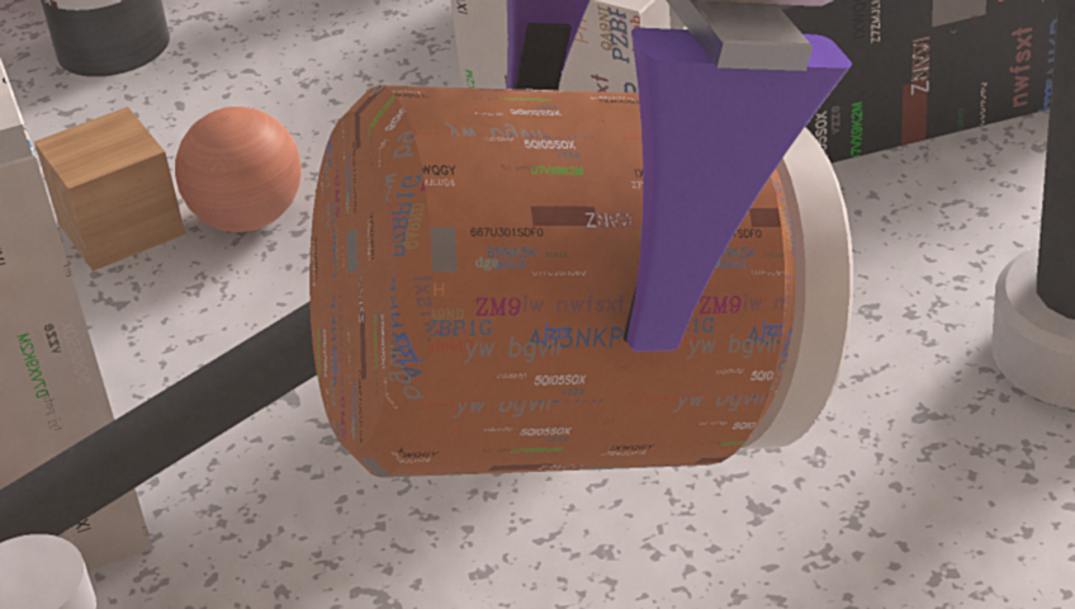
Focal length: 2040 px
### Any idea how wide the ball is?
55mm

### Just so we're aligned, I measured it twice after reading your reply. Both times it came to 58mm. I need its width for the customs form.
58mm, as you mentioned.

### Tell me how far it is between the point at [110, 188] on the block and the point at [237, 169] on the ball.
Straight line: 61mm.

